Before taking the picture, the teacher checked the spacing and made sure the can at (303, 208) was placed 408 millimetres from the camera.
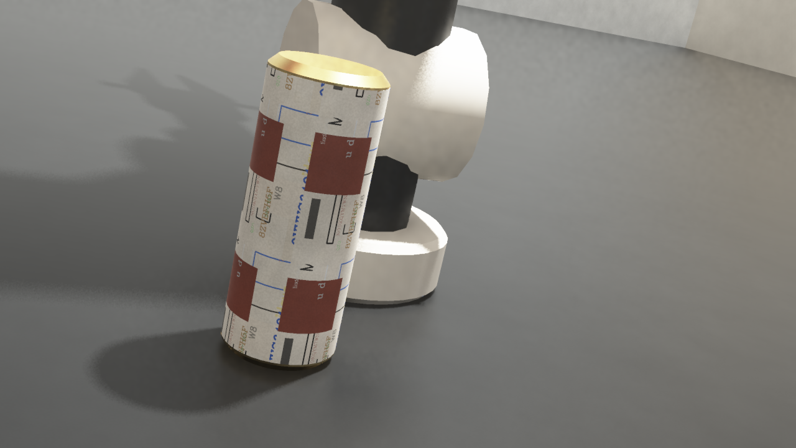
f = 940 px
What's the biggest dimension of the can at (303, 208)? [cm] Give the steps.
Depth = 40.8 cm, as given
Edge pixels: (267, 367), (332, 56)
Size in the image = √((332 − 267)² + (367 − 56)²) = 318 px
Physical size = depth × size in the image ÷ focal length = 40.8 × 318 ÷ 940 = 13.8 cm
